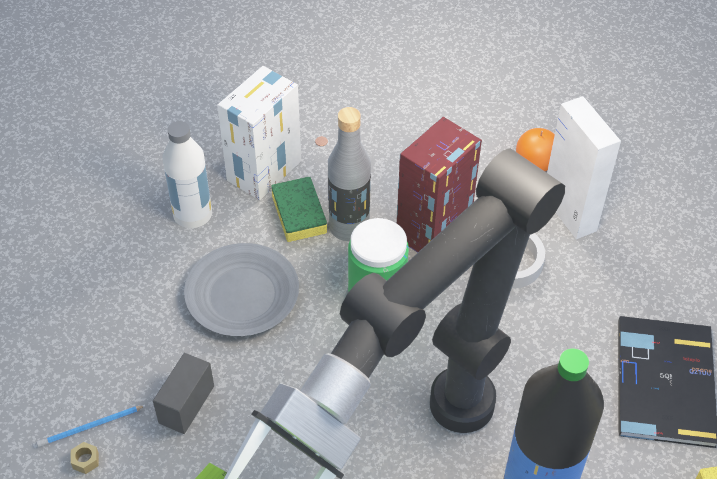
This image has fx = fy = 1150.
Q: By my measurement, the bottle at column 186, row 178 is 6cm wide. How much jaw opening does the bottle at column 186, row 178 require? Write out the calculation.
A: Real size: about 6.0 cm (from the question)
No estimate is needed, so the answer is 6.0 cm.
